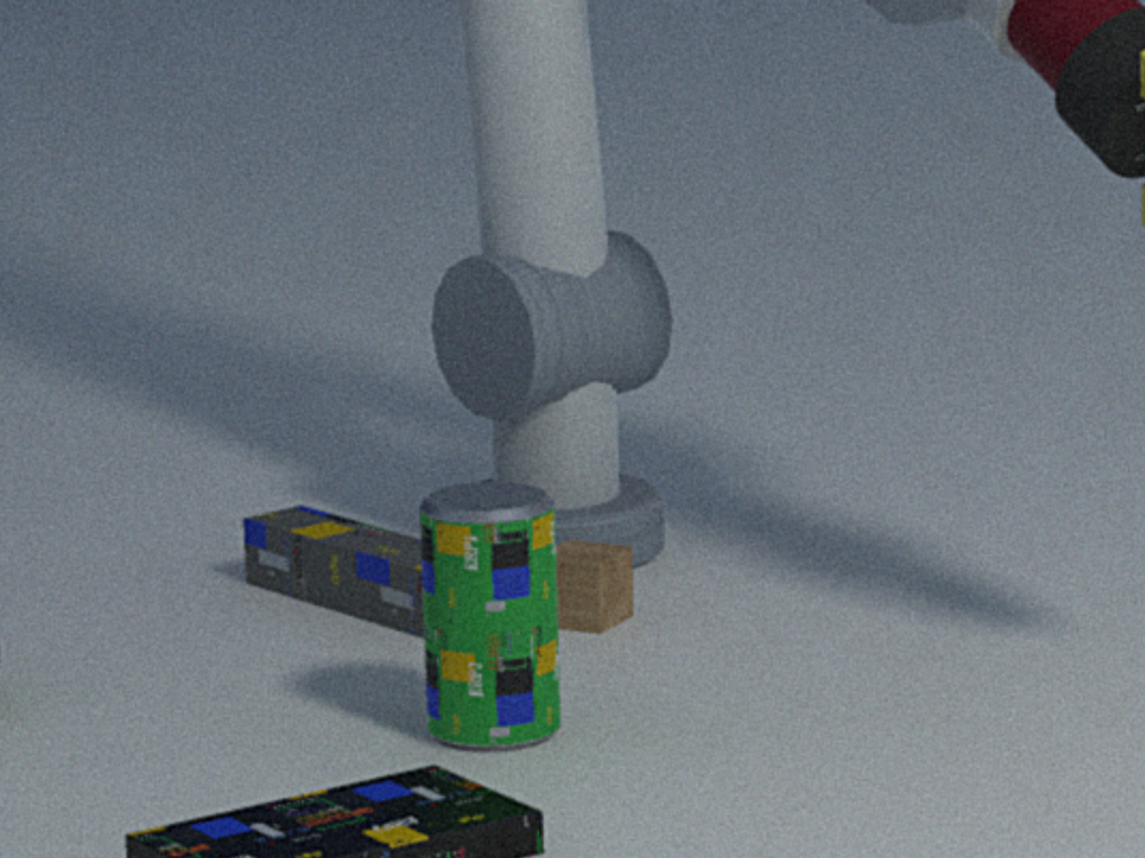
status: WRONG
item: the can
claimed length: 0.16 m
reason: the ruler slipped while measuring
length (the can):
0.13 m.
